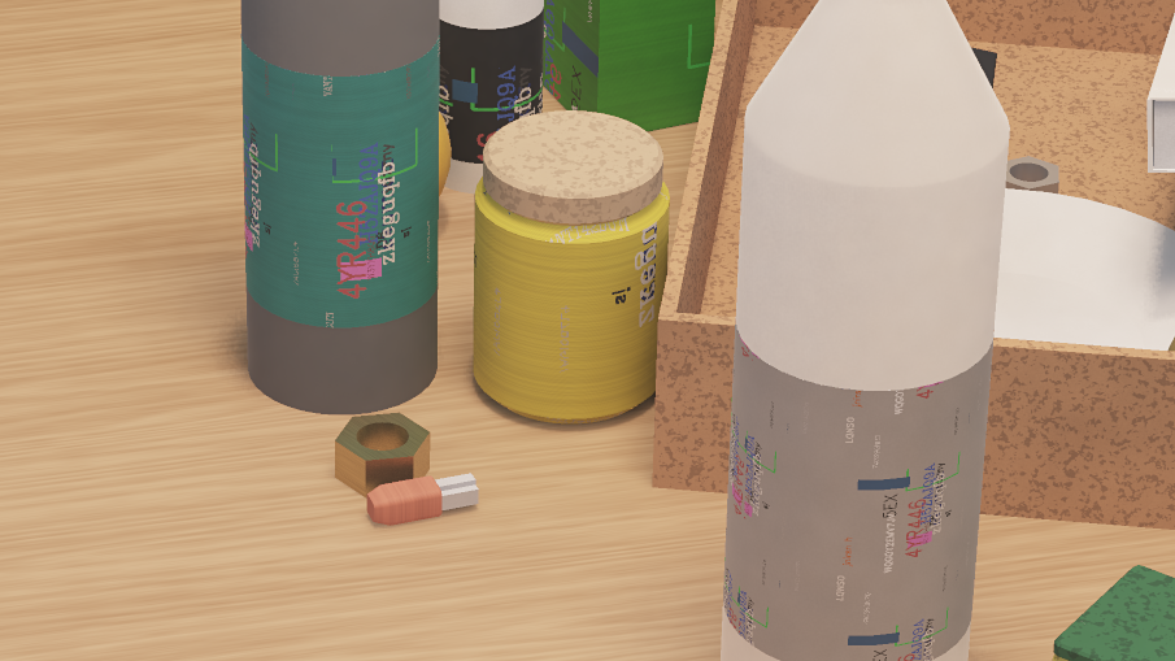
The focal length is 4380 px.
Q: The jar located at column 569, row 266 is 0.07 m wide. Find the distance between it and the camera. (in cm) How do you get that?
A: Real size = 7.0 cm (as stated)
Edge pixels: (473, 266), (666, 268)
Size in the image = √((666 − 473)² + (268 − 266)²) = 193 px
Depth = focal length × real size / size in the image = 4380 × 7.0 / 193 = 158.9 cm
